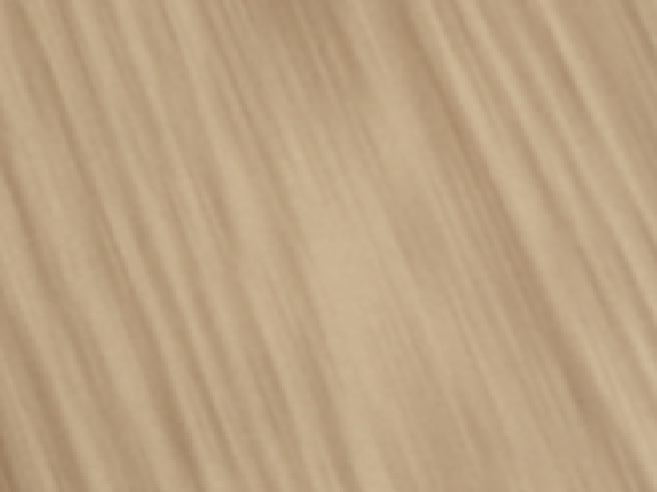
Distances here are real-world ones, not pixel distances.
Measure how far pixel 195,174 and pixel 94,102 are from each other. Approximately 1.7 centimetres
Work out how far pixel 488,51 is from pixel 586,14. Approximately 1.4 centimetres
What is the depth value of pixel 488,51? Approximately 18 centimetres
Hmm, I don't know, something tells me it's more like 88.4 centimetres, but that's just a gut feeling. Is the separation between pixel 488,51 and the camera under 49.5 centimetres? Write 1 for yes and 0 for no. 1
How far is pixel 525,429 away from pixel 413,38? Approximately 5.3 centimetres
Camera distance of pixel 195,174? Approximately 17.9 centimetres
